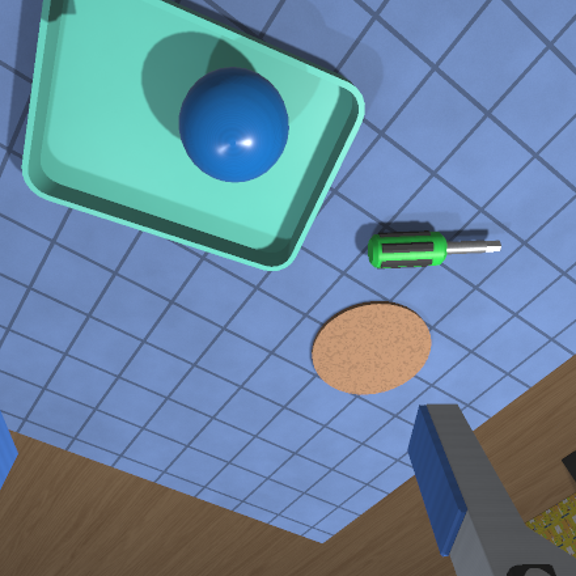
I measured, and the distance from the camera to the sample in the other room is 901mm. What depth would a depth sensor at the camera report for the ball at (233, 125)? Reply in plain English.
Roughly 214mm from the viewpoint.
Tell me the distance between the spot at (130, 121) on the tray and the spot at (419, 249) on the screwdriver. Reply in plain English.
Close to 191mm.
